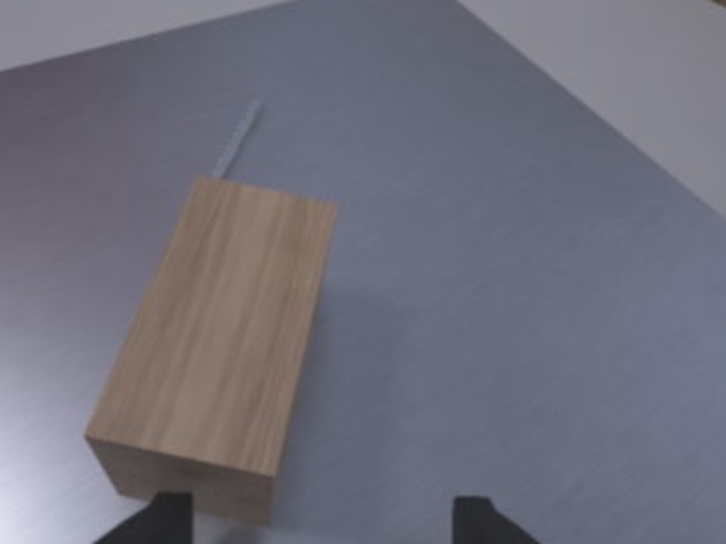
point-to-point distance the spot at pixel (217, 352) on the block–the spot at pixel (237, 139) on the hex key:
0.146 m
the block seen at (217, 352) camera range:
0.165 m
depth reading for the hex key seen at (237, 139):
0.282 m
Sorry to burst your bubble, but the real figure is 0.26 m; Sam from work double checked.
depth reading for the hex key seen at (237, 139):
0.26 m
